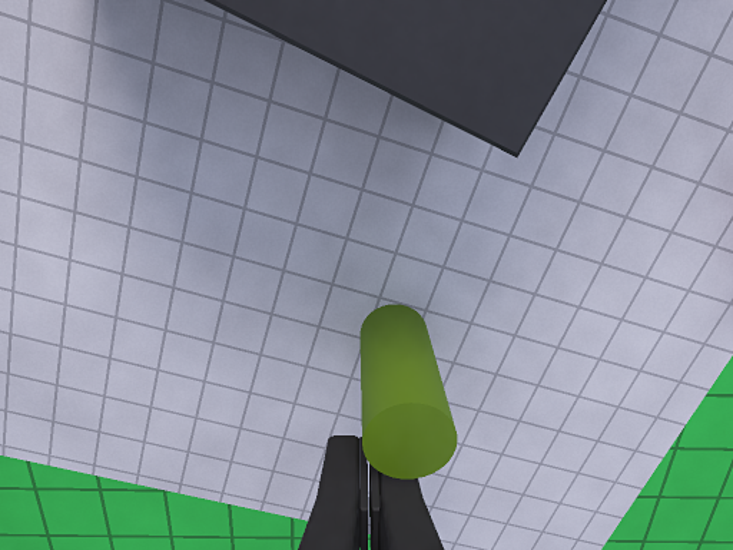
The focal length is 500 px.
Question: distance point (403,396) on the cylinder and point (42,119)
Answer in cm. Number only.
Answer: 13.8

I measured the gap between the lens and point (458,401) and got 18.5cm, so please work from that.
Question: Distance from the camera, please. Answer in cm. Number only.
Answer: 18.5

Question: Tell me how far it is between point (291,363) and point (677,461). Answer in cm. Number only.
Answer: 15.8

